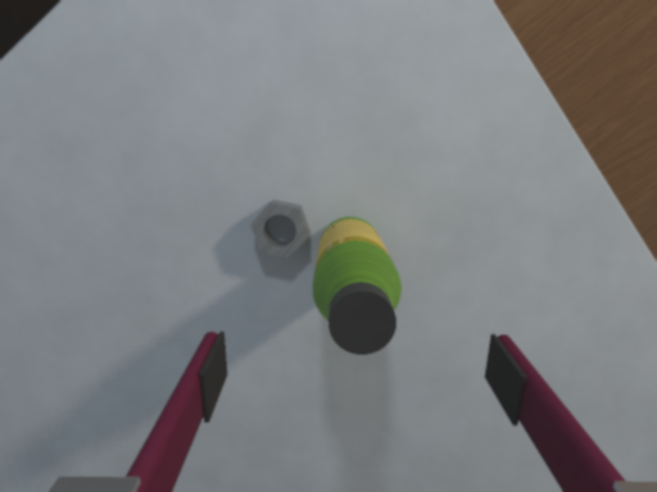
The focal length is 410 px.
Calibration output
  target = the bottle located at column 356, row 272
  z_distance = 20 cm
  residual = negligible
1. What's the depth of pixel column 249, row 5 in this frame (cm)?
28.8
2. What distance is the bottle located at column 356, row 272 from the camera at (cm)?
20
